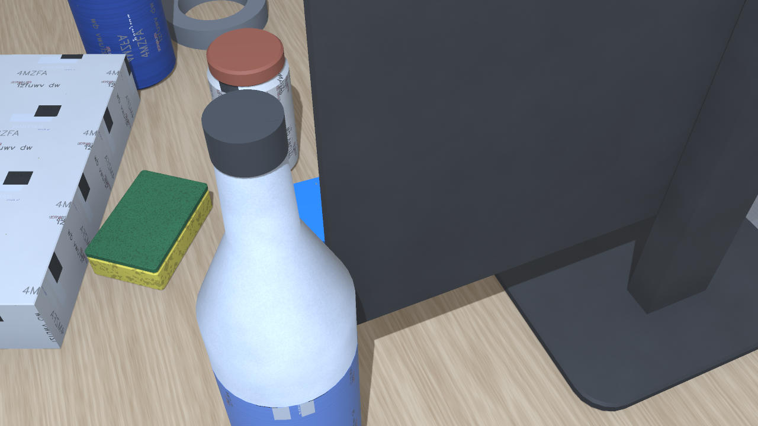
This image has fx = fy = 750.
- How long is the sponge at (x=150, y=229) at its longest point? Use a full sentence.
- Along its longest axis, the sponge at (x=150, y=229) measures 9.8 cm.
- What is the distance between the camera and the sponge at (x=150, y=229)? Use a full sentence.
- The z-distance from the camera to the sponge at (x=150, y=229) is 59.5 cm.
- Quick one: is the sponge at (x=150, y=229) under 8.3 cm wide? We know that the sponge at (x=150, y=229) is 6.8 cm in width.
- yes
